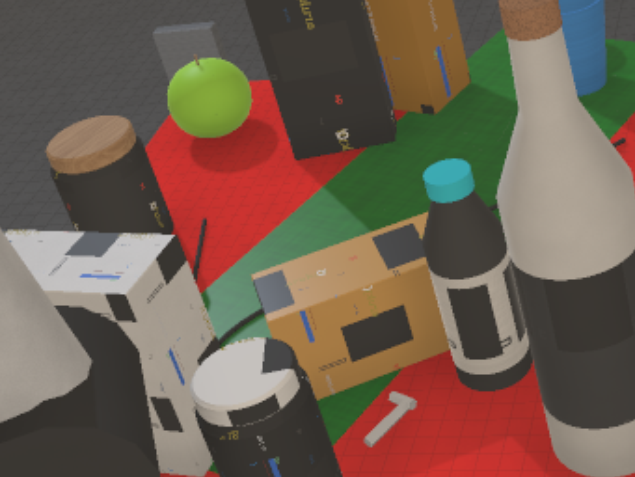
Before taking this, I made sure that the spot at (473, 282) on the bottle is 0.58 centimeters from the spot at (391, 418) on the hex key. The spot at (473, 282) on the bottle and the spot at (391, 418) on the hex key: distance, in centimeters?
0.58 centimeters can't be right. It looks like about 11.2 centimeters.
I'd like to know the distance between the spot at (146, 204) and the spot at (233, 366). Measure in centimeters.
40.2 centimeters
